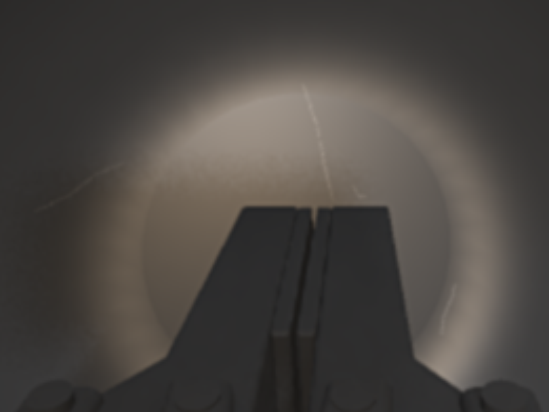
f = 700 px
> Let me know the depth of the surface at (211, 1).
around 4.7 inches
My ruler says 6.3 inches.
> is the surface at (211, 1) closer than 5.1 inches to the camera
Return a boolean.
false
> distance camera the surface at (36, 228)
around 6.6 inches
